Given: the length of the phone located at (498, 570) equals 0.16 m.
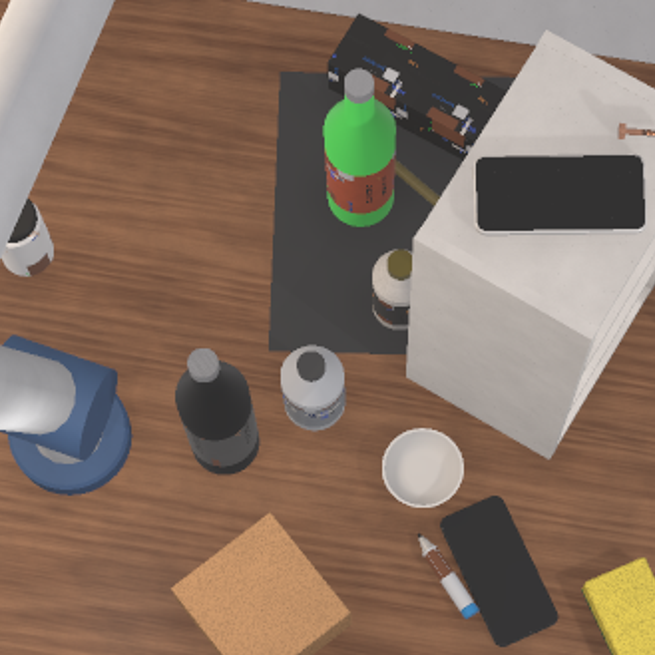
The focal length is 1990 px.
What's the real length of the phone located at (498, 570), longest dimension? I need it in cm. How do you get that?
Real size ~ 16.0 cm, as given
Answer: 16.0 cm
